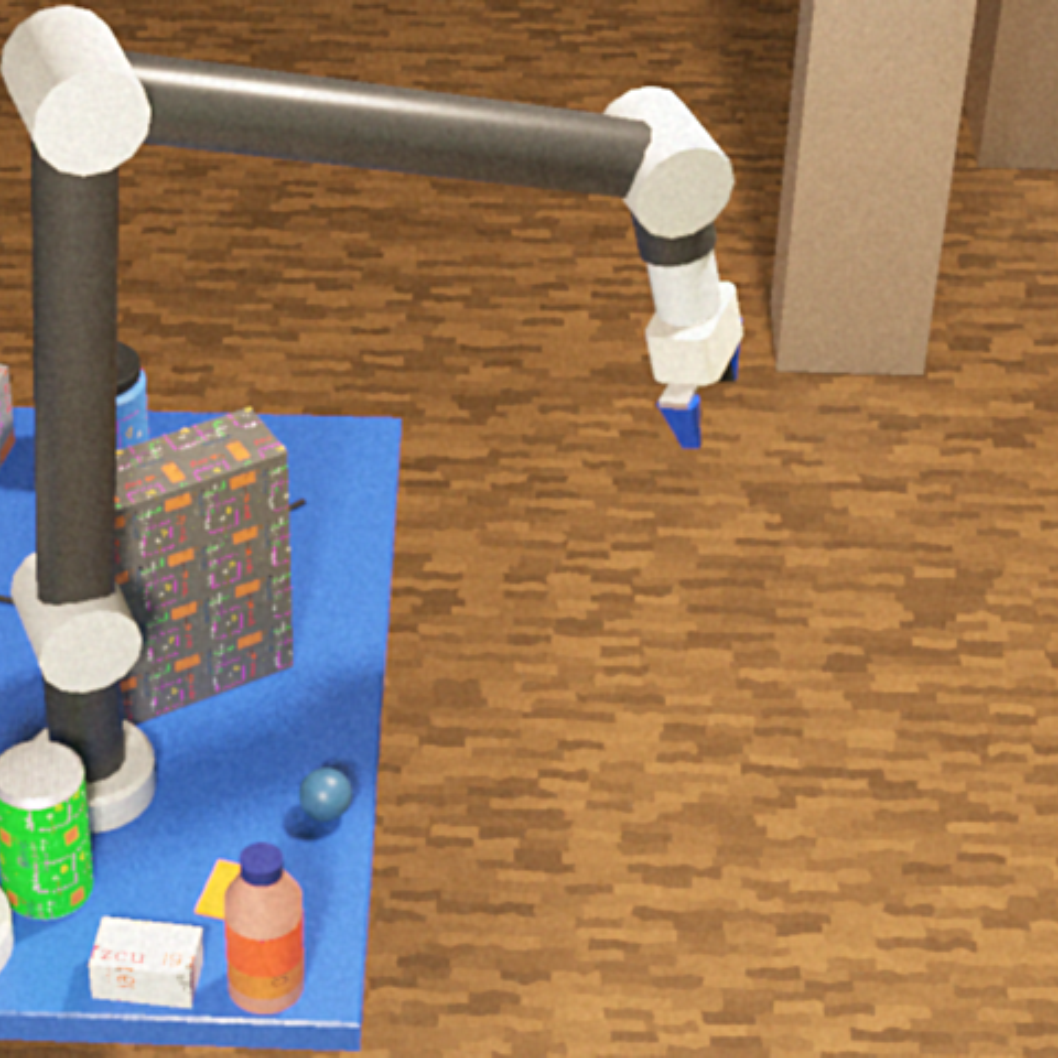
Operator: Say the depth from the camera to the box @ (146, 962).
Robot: The box @ (146, 962) sits 2.1m from the camera.
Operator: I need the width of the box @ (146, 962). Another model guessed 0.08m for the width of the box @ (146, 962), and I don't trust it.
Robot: The physical width of the box @ (146, 962) comes out to 0.07m.
